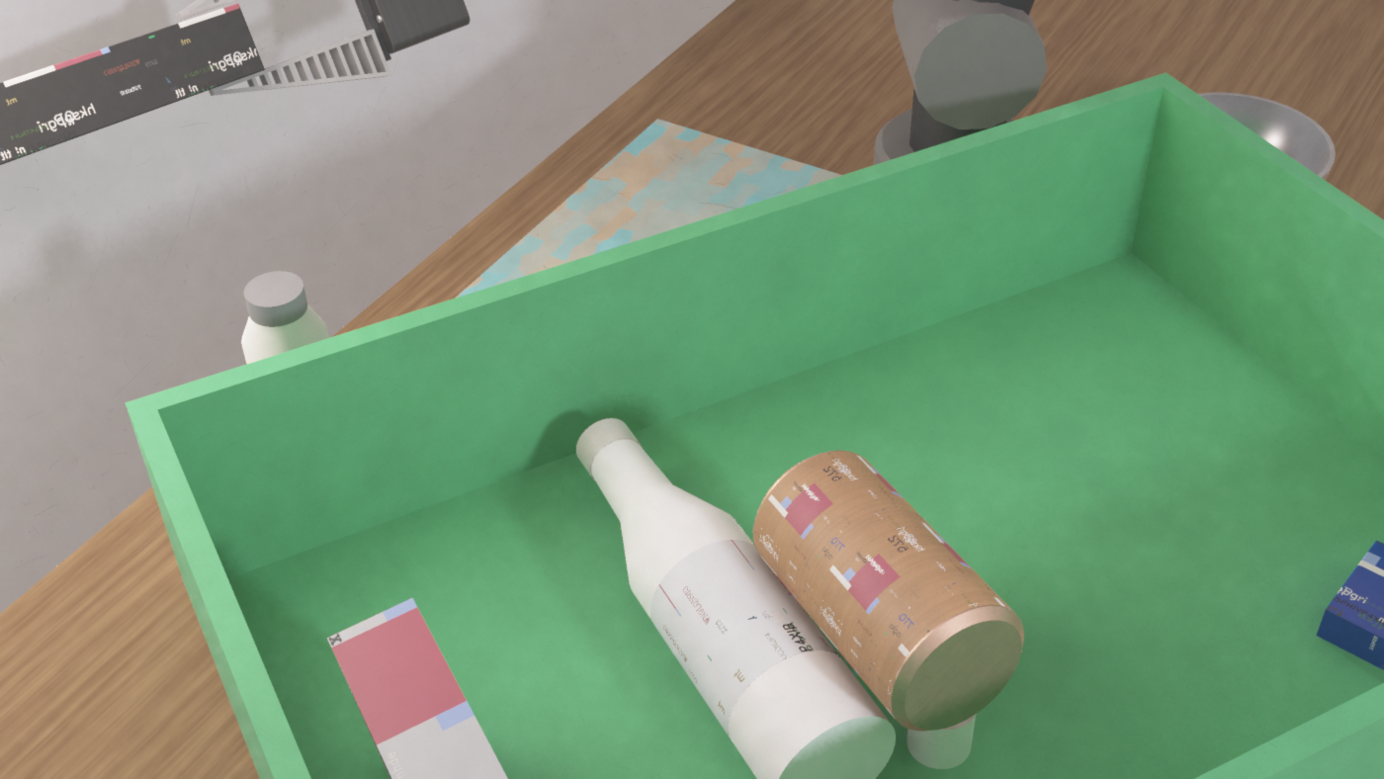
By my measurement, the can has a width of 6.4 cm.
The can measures 6.4 cm across.
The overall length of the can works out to 13.3 cm.
